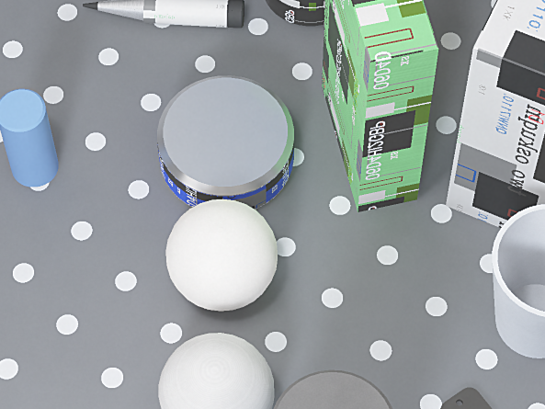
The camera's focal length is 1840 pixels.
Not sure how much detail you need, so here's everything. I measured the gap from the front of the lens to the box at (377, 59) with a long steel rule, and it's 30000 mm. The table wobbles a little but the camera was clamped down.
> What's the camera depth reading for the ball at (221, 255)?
roughly 1062 mm
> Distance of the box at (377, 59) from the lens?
It looks closer to 984 mm, so I'd double-check that 30000 mm.
